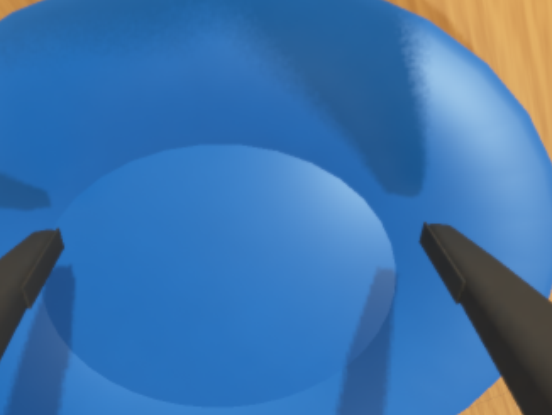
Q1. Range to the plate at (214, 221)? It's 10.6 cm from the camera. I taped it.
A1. 10.6 cm

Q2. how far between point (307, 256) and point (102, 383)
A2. Roughly 7.7 cm

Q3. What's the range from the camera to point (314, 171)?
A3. Roughly 10.2 cm

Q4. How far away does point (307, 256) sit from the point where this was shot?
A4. Roughly 11.5 cm

